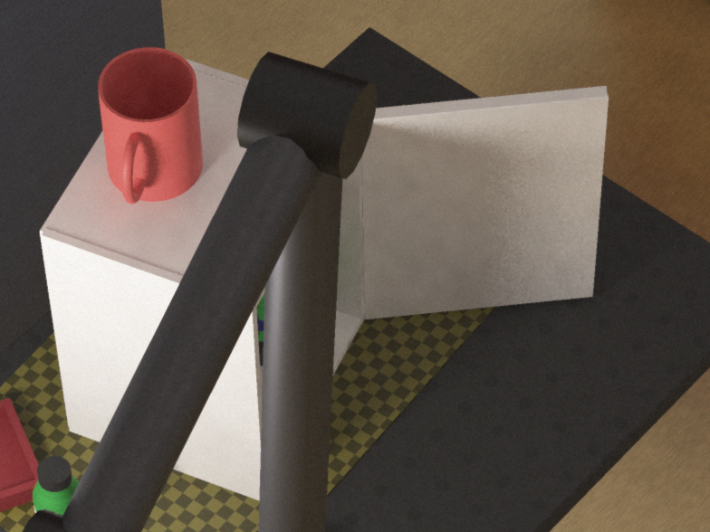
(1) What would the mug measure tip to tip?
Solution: 0.4 ft
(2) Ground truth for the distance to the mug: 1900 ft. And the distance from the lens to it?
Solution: It looks closer to 9 ft, so I'd double-check that 1900 ft.
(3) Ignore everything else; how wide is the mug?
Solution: 0.3 ft
